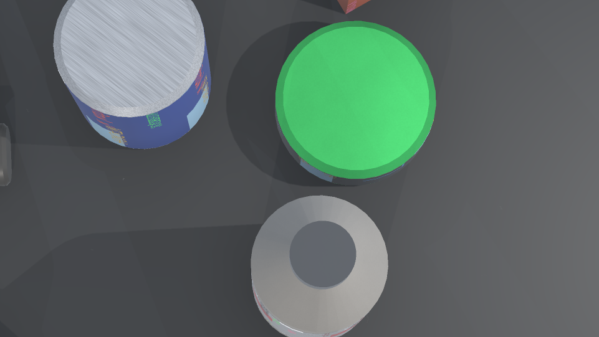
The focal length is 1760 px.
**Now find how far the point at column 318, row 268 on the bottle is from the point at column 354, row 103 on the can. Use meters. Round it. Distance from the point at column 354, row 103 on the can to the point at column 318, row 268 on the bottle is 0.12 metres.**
Straight line: 0.12 metres.

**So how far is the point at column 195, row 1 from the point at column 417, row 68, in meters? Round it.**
It comes to 0.1 metres.

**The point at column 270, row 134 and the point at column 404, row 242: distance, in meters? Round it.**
I get 0.07 metres.

